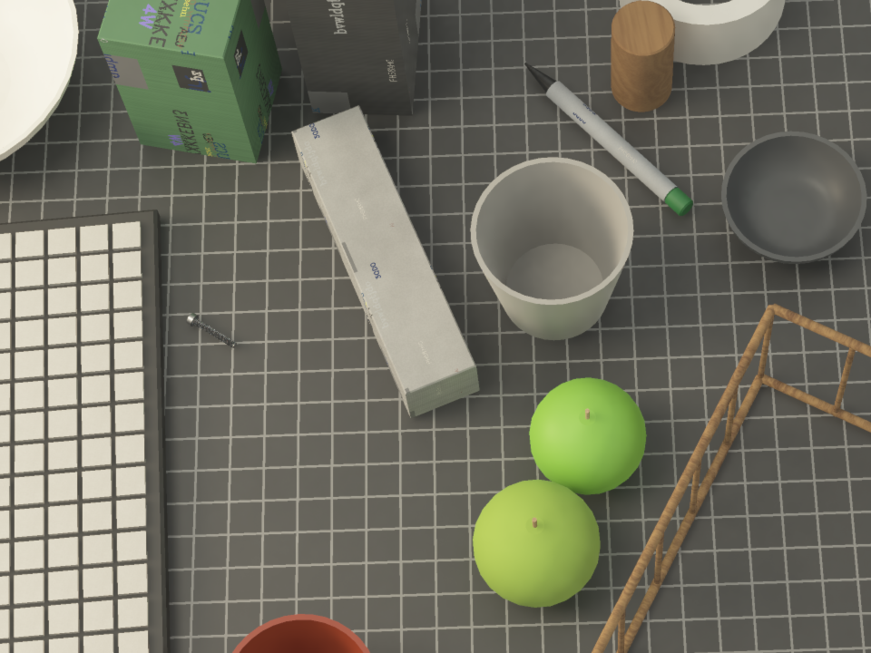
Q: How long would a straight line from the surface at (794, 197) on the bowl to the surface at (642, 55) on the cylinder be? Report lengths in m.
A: 0.13
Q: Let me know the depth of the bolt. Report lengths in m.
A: 1.31
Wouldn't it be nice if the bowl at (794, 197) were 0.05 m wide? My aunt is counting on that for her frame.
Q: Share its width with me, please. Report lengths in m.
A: 0.08
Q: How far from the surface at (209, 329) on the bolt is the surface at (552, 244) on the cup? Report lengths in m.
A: 0.21
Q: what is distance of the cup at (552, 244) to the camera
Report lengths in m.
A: 1.33
